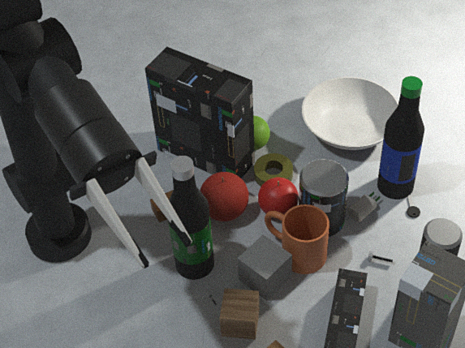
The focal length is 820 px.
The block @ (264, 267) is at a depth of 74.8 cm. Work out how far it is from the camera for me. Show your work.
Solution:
Depth = 74.8 cm (as stated)
No estimate is needed, so the answer is 74.8 cm.
